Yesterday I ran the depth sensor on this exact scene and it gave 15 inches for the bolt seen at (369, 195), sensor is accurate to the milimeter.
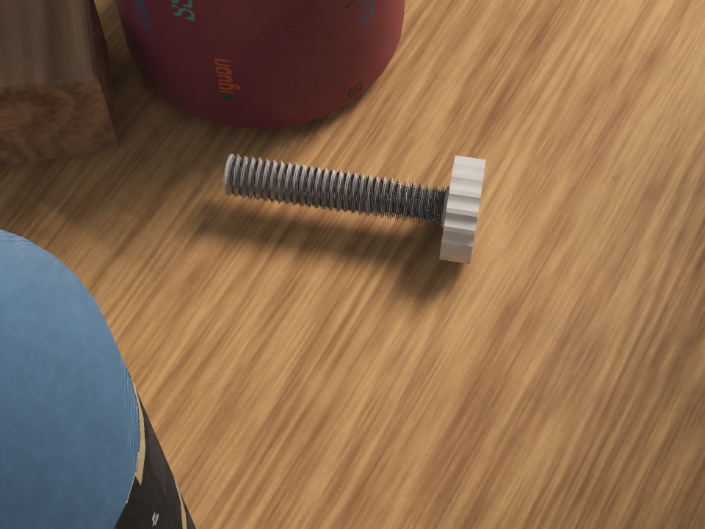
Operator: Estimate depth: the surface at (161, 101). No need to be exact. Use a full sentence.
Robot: The surface at (161, 101) sits 17 inches from the camera.
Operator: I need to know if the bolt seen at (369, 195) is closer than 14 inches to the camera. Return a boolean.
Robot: false
